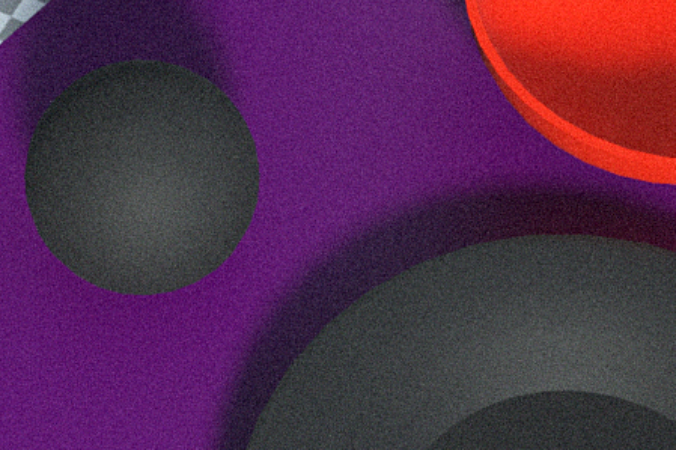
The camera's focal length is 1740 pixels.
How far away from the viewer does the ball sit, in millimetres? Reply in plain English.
Around 462 mm.

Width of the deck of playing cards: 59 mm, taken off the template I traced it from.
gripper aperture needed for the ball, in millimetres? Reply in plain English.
About 65 mm.

